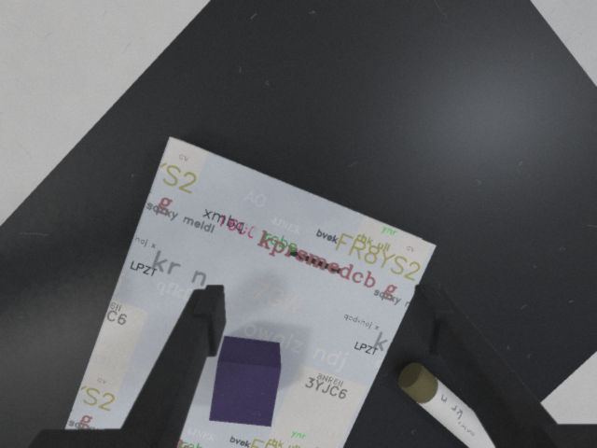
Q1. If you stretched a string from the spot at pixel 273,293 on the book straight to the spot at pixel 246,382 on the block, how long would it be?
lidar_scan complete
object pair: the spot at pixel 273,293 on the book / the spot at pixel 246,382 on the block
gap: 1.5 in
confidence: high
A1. 1.5 in

